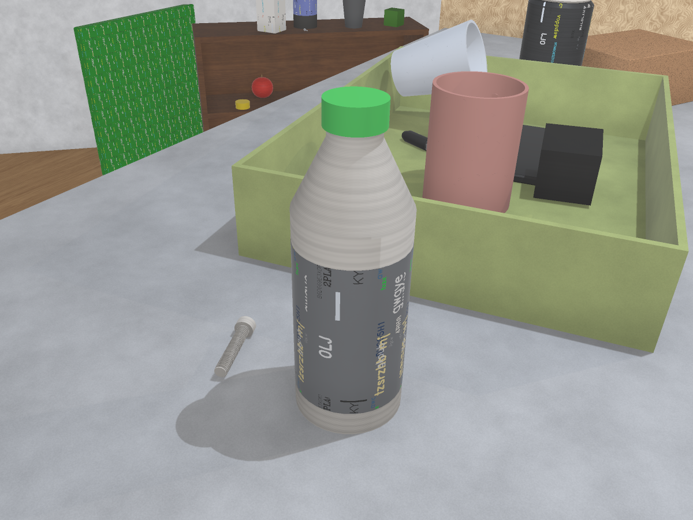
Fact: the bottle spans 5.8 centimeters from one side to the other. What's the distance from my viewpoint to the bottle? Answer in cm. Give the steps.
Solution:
Actual span = 5.8 cm (from the question)
Edge pixels: (291, 260), (412, 260)
Span in the image = 412 − 291 = 121 px
Focal length ≈ 640 px
Distance = focal length × actual span ÷ span in the image = 640 × 5.8 ÷ 121 = 30.7 cm
